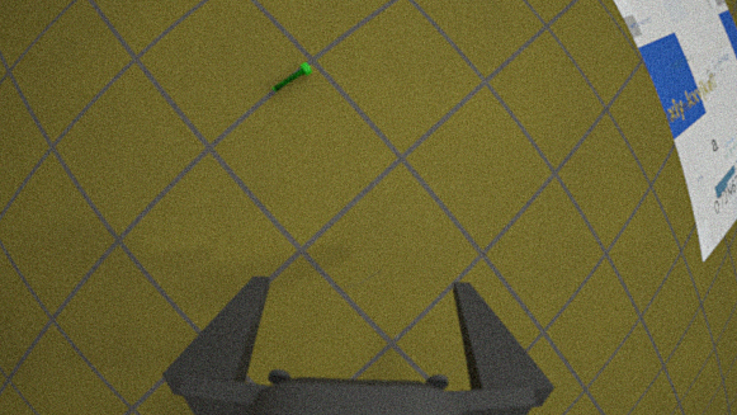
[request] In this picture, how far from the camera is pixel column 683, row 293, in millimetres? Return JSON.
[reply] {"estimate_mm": 204}
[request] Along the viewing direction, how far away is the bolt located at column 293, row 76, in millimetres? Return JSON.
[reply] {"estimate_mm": 154}
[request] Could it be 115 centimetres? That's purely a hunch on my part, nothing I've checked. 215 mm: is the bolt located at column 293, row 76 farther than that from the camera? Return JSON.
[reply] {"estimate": false}
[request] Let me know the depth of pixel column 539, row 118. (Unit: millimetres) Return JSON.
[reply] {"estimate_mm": 180}
